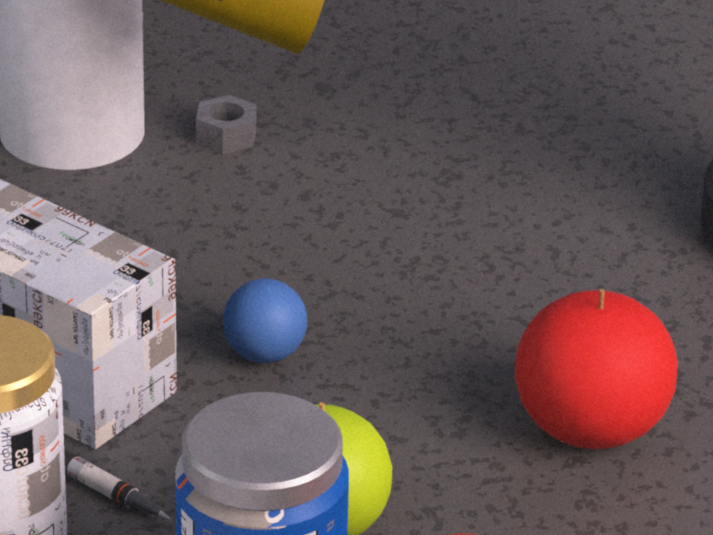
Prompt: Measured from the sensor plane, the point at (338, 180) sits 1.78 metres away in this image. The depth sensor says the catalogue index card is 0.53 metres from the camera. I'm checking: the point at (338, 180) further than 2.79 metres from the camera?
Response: no

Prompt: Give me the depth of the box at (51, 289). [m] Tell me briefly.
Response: 1.54 metres from the camera.

